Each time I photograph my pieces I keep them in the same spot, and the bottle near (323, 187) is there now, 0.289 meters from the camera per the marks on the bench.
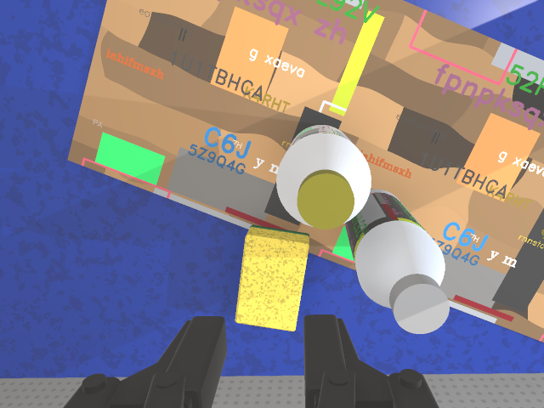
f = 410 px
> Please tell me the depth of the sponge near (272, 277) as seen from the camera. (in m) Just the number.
0.52
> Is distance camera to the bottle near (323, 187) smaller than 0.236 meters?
Nope.
